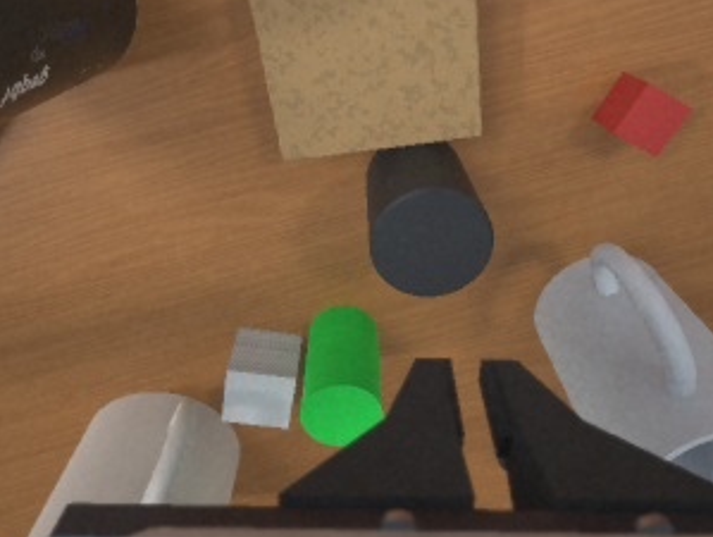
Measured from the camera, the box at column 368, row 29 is 20.1 cm away.
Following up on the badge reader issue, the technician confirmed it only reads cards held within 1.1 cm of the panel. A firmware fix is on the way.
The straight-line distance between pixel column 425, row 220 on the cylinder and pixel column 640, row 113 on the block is 10.5 cm.
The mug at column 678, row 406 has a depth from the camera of 19.6 cm.
